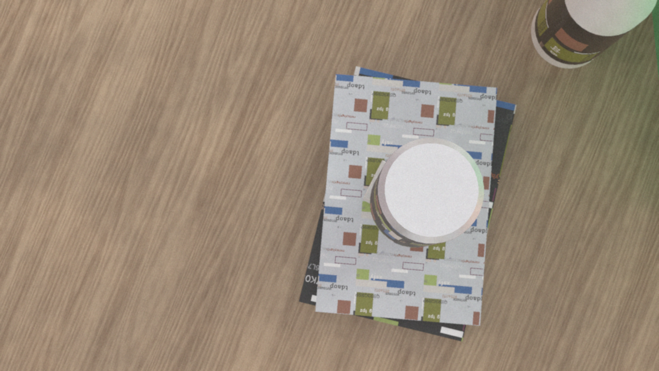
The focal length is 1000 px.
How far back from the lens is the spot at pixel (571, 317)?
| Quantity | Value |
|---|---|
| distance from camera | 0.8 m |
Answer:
0.8 m.
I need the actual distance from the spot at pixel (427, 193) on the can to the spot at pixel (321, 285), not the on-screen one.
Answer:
0.178 m.
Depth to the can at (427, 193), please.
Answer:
0.62 m.
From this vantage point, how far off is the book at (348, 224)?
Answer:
0.772 m.
